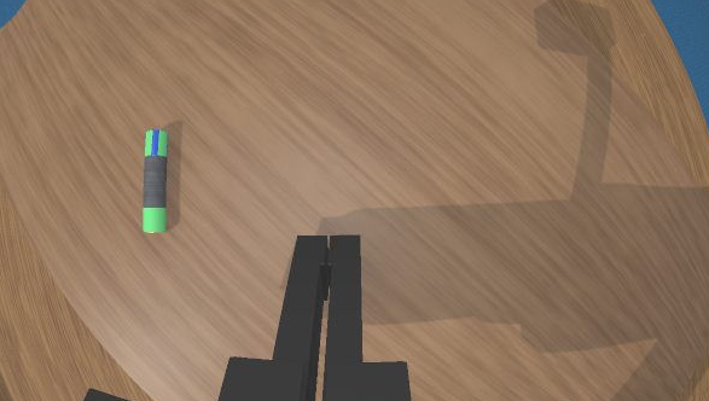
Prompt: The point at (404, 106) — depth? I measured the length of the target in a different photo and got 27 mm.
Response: It's about 143 mm away.

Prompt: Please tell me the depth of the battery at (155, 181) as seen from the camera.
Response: 130 mm from the camera.

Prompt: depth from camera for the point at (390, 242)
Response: Around 140 mm.

